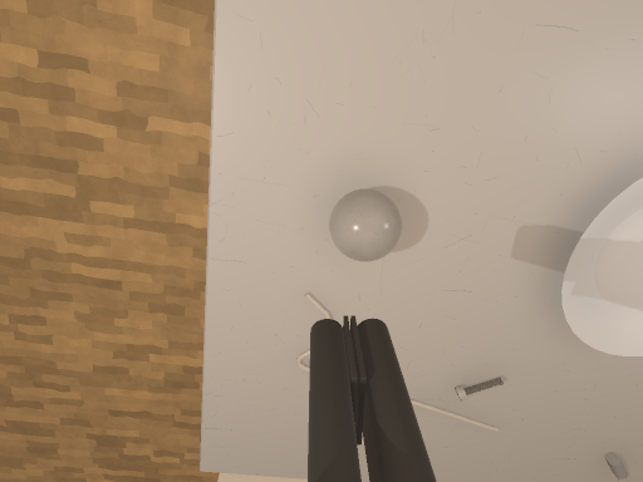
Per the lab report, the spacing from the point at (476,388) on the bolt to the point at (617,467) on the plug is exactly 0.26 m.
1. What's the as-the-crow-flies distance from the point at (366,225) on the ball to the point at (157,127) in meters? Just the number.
0.903
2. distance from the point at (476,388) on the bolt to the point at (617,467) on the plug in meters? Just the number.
0.26
